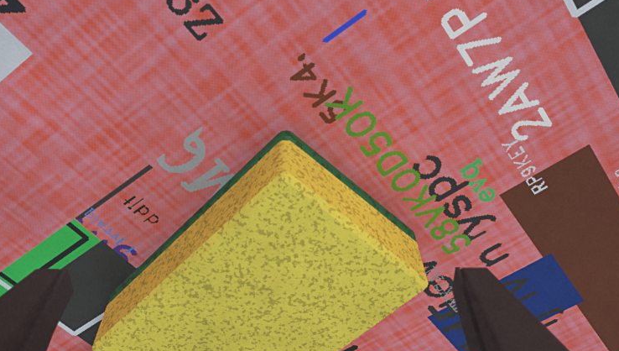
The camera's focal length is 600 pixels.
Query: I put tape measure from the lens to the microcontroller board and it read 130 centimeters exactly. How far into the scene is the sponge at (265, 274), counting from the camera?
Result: 21 centimeters.
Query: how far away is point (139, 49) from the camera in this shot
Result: 19.7 centimeters.
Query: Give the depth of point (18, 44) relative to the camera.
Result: 19.5 centimeters.
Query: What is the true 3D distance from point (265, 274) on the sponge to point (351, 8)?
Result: 9.4 centimeters.
